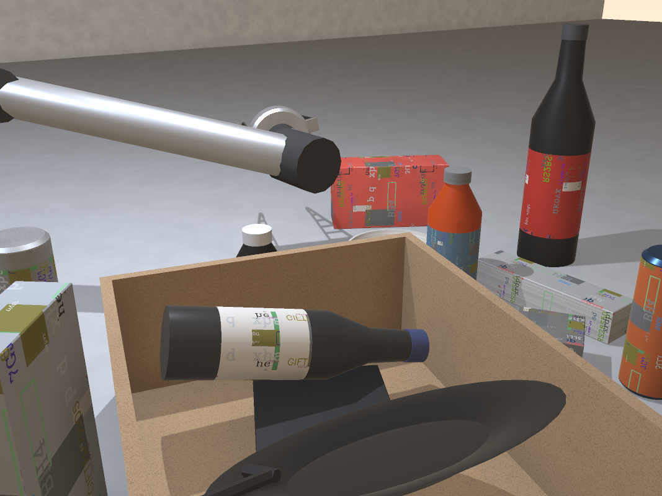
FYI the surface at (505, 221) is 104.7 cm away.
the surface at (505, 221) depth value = 104.7 cm.
